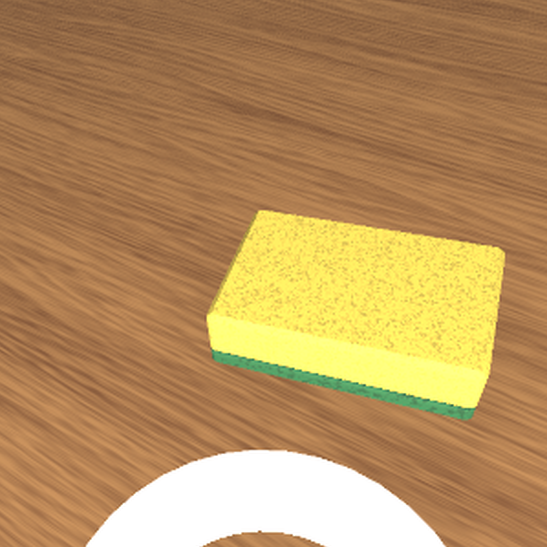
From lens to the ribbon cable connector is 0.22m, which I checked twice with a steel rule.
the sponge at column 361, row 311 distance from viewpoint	0.219m
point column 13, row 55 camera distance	0.403m
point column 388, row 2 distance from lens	0.424m
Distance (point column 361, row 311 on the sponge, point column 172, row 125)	0.173m
